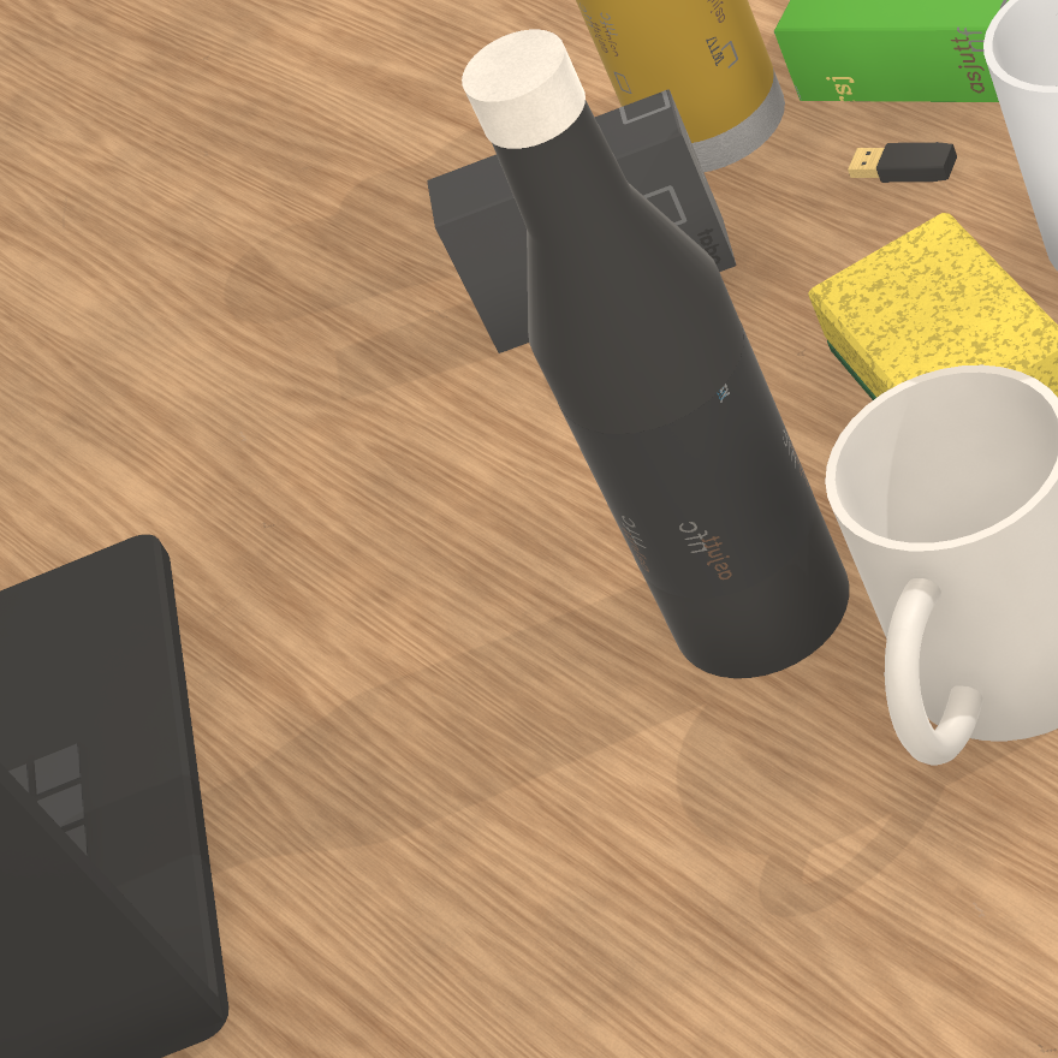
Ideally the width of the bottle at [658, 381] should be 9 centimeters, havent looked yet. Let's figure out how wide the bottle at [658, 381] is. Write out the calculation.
Depth ≈ 87.2 cm
Edge pixels: (554, 396), (733, 308)
Size in the image = sqrt((733 - 554)^2 + (396 - 308)^2) = 199 px
Focal length ≈ 2970 px
True size = depth * size in the image / focal length = 87.2 * 199 / 2970 = 5.8 cm
